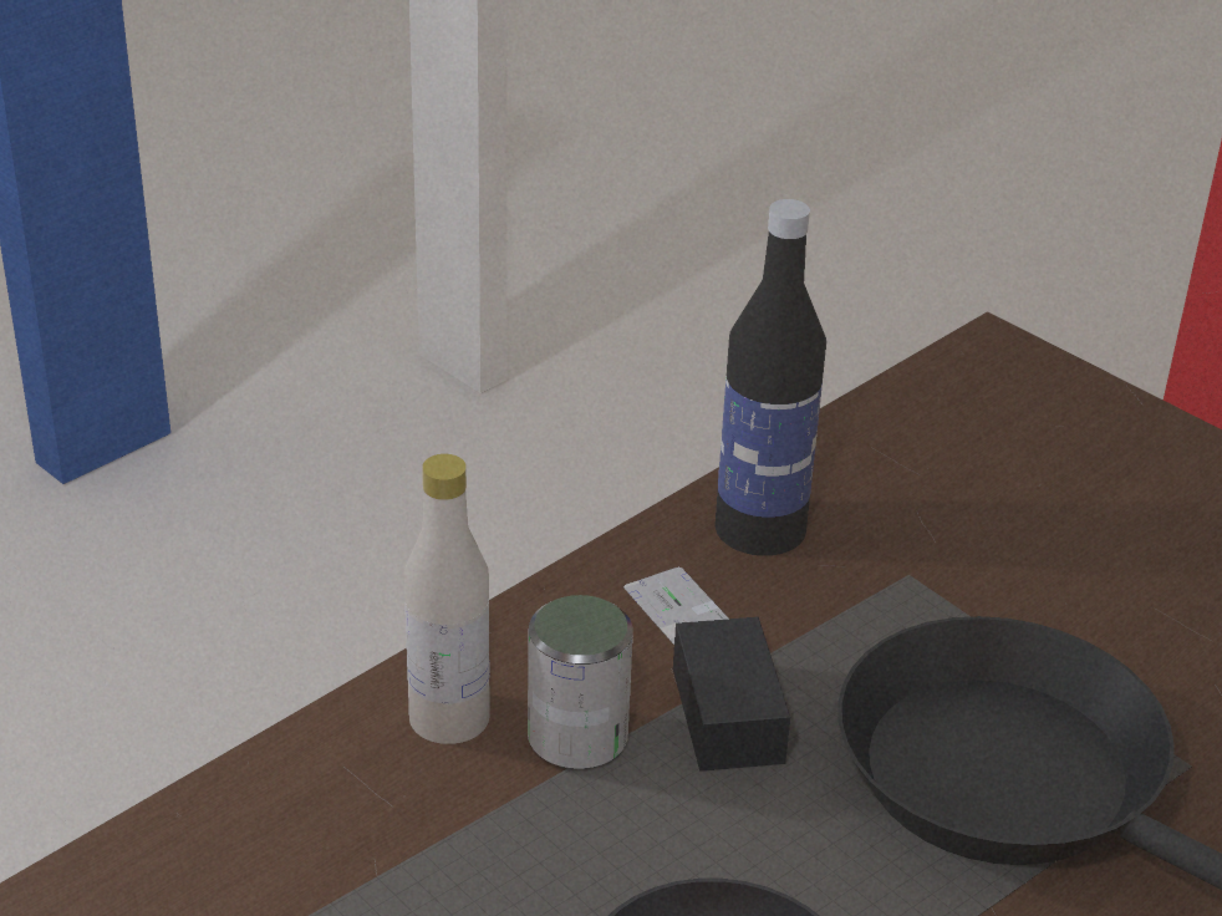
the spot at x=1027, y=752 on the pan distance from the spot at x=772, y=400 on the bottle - 33 centimetres.
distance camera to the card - 177 centimetres.
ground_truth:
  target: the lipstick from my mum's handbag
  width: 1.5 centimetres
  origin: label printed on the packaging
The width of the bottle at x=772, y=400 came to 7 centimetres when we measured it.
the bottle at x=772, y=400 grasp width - 7 centimetres.
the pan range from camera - 154 centimetres.
